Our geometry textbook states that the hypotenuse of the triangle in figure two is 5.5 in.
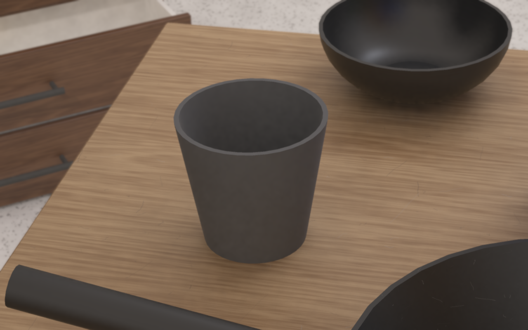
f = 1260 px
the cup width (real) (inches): 3.1
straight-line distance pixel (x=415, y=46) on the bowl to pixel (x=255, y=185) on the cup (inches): 11.8
